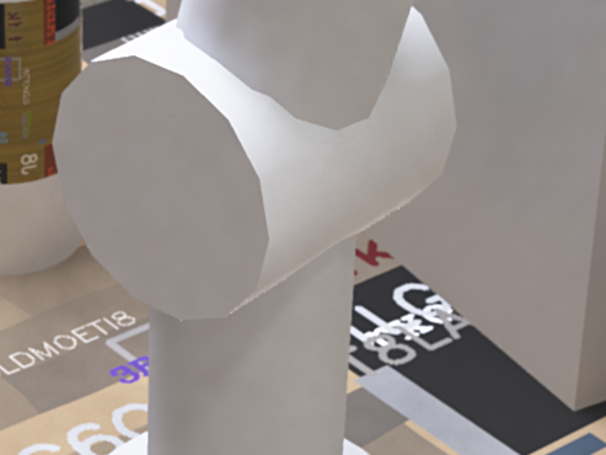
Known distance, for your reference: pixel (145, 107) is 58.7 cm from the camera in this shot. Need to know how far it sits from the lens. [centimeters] It's 58.7 centimetres, as stated.
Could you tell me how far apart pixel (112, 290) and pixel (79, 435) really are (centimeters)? I get 7.5 centimetres.
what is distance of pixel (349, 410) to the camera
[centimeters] Depth: 75.8 centimetres.
